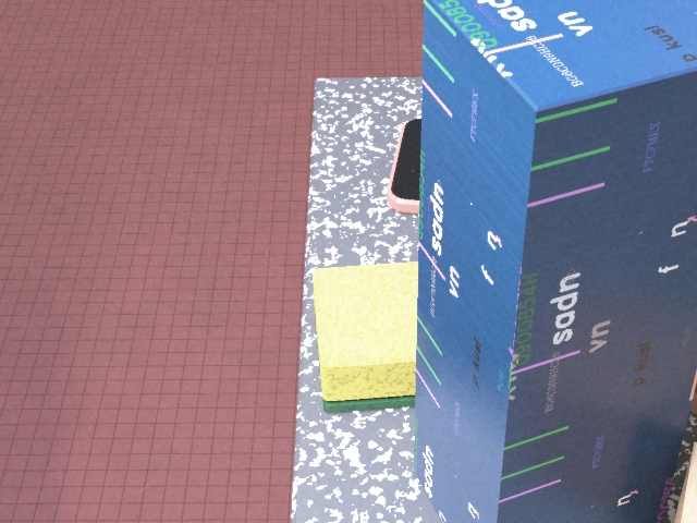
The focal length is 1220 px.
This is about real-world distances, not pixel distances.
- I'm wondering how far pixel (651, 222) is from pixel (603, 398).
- approx. 7 cm
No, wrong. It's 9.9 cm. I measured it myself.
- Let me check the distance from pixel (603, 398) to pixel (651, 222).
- 9.9 cm
